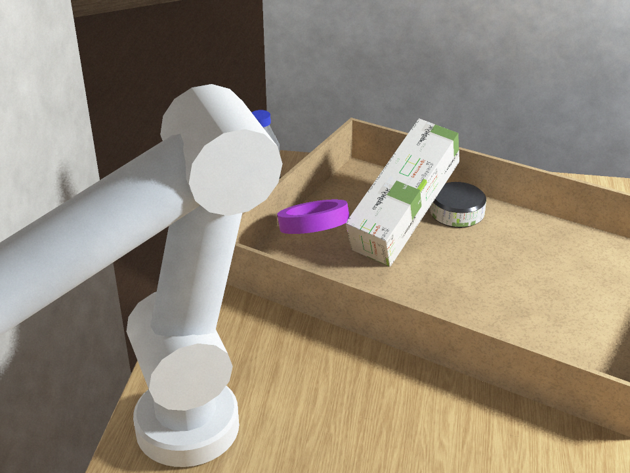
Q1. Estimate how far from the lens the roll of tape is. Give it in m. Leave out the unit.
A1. 1.31

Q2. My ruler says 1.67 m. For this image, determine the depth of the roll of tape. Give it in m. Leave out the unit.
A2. 1.67

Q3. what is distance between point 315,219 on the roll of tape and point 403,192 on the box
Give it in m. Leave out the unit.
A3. 0.18

